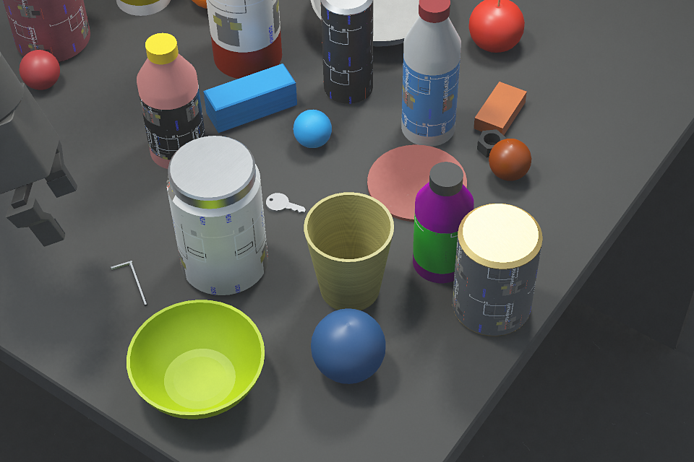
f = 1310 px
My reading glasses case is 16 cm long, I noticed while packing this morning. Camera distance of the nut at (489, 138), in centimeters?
135.9 cm
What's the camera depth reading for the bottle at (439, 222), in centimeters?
118.1 cm
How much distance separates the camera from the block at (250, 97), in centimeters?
136 cm
